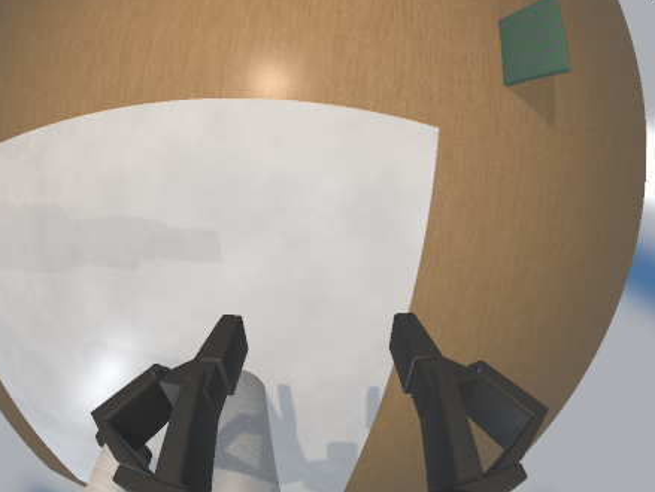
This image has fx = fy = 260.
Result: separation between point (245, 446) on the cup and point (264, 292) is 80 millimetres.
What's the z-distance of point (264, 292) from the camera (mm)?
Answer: Depth: 135 millimetres.
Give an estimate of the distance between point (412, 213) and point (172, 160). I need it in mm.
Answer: 128 millimetres
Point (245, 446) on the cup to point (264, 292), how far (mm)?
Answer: 80 millimetres, as you mentioned.
